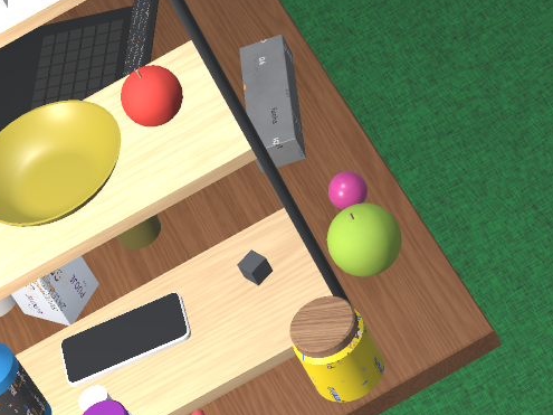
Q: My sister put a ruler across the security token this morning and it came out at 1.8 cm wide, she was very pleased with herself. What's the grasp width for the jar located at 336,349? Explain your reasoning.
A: Depth ≈ 270.6 cm
Endpoints: (304, 366), (368, 331)
Span in pixels = sqrt((368 - 304)^2 + (366 - 331)^2) = 73 px
Focal length ≈ 2600 px
Physical span = depth * span in pixels / focal length = 270.6 * 73 / 2600 = 7.6 cm
